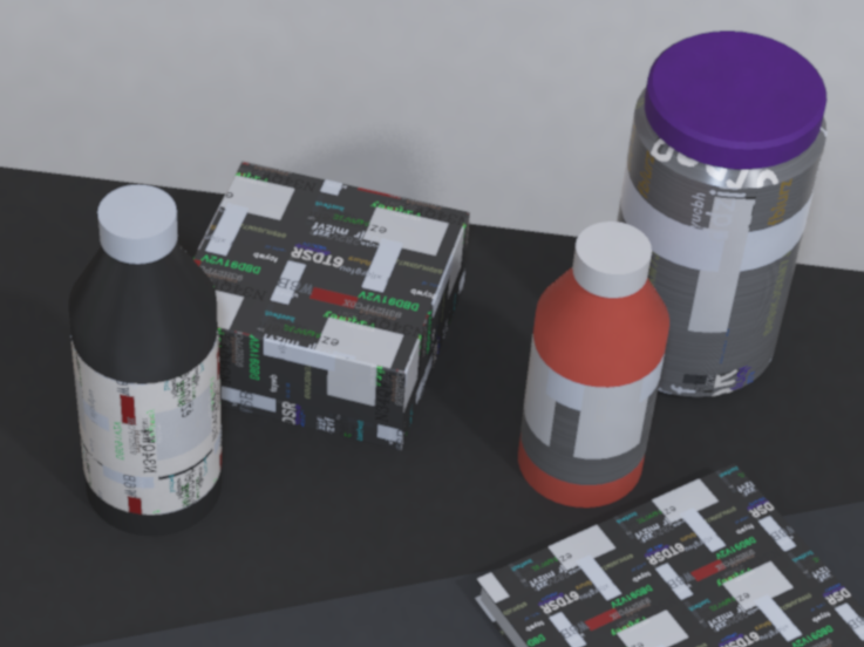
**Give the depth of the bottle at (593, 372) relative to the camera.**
94 centimeters

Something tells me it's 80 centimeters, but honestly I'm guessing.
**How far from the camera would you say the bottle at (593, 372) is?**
94 centimeters

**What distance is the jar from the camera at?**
95 centimeters

